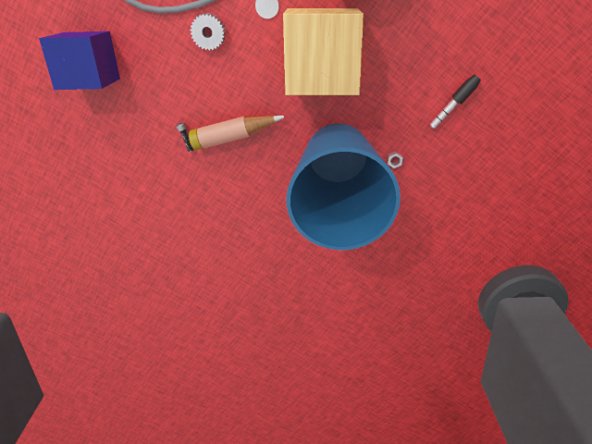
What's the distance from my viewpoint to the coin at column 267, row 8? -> 37.1 cm.
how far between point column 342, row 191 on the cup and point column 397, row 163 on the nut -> 5.8 cm.
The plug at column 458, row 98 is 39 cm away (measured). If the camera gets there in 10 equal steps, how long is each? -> 3.9 cm.
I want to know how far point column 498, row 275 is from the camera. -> 48.5 cm.
